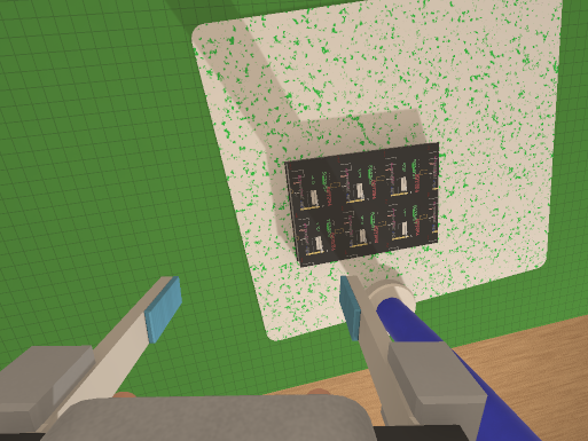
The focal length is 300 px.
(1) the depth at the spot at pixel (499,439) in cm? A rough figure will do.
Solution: Around 20 cm.
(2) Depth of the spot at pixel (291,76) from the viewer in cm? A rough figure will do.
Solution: The depth is 38 cm.
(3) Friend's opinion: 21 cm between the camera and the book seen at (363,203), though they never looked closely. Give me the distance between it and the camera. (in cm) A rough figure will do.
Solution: I'd estimate 40 cm.
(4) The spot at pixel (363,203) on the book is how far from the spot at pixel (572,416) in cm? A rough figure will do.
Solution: The distance is about 270 cm.
